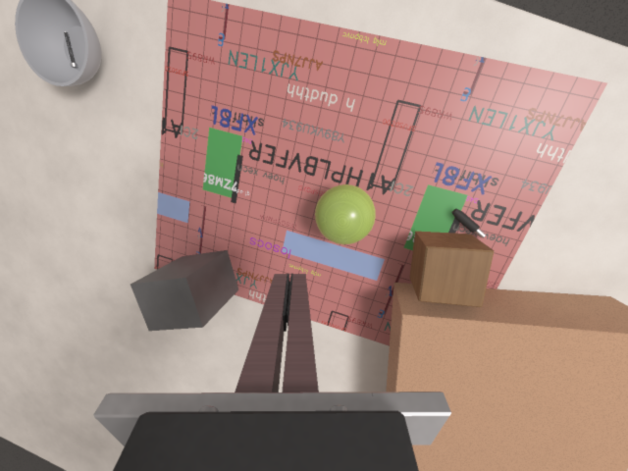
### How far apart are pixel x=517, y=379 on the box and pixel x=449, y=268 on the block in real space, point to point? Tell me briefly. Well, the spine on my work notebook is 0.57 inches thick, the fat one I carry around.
Somewhere around 4.5 inches.

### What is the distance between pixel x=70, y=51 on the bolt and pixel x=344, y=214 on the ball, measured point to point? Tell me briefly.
It comes to 13.3 inches.

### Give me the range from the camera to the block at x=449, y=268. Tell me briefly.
Around 8.7 inches.

